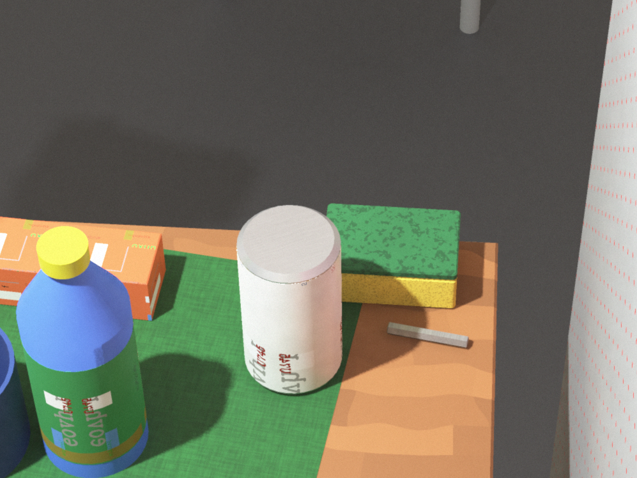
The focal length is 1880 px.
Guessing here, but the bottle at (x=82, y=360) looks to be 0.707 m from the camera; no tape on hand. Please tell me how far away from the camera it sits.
1.123 m
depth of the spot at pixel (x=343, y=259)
1.286 m
